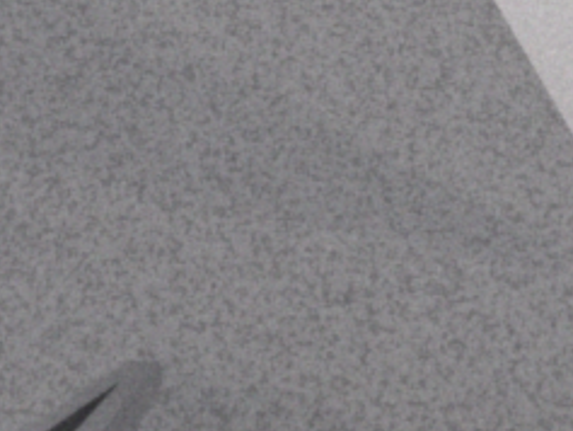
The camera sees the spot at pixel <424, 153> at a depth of 13.9 centimeters.
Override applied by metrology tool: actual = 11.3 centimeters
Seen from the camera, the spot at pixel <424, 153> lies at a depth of 11.3 centimeters.
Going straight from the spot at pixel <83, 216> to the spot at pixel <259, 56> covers 4.2 centimeters.
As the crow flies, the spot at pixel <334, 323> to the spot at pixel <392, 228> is 1.8 centimeters.
